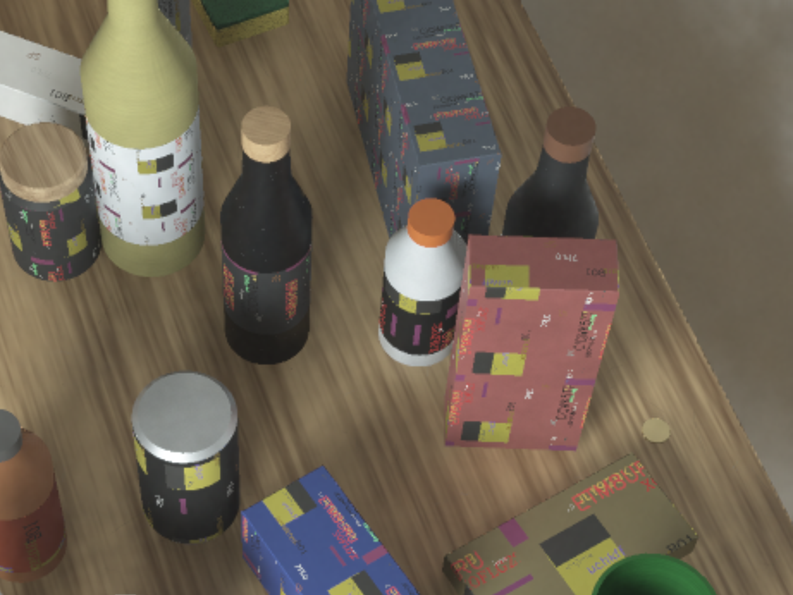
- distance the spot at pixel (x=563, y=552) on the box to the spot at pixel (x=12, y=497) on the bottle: 0.36m
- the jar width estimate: 0.06m
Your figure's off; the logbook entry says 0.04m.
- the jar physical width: 0.04m
